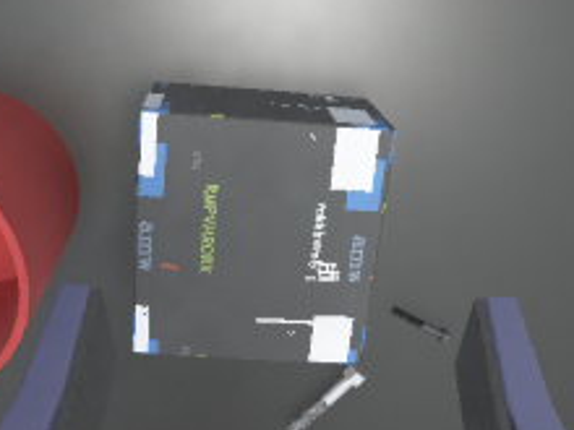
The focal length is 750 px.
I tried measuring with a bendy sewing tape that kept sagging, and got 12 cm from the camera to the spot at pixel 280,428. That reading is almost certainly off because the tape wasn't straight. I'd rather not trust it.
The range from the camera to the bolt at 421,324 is 33 cm.
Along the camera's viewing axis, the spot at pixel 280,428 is 34.9 cm out.
